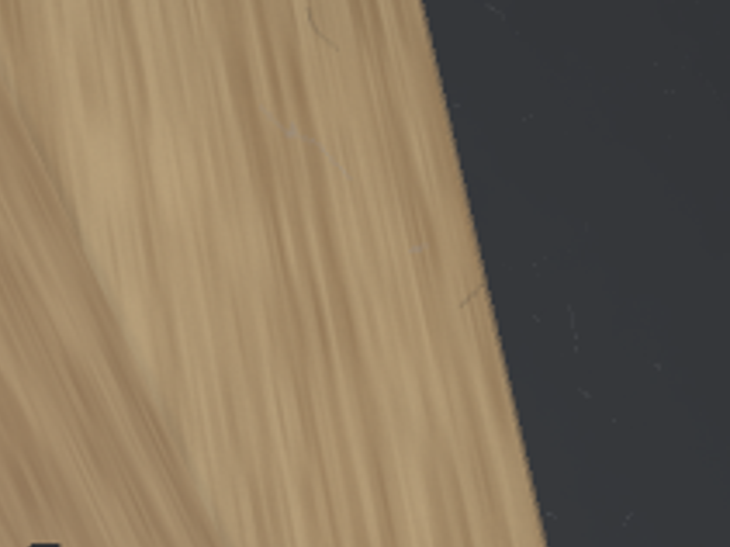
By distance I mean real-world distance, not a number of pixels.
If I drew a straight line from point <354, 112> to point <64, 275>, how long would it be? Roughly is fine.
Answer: 0.06 m
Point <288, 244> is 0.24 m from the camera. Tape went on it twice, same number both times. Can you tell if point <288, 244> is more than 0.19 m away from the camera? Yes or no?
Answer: yes
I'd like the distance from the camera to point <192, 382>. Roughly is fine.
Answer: 0.22 m
